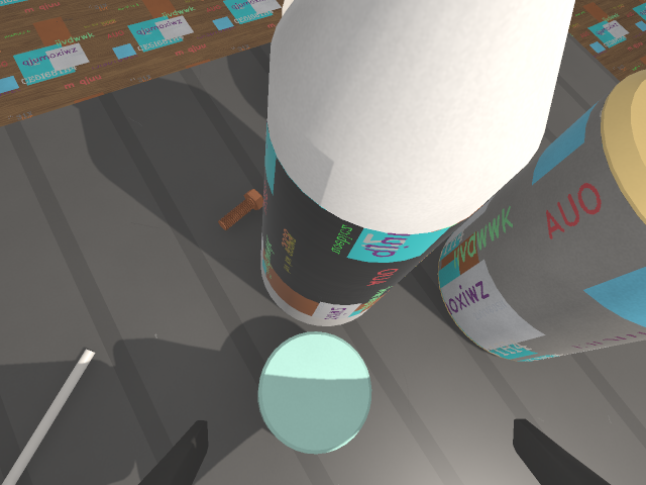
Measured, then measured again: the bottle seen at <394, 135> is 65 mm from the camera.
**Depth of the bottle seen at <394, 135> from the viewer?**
You said it's 65 mm.

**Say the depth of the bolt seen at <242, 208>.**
The camera is 188 mm from the bolt seen at <242, 208>.

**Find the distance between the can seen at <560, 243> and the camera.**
117 mm.

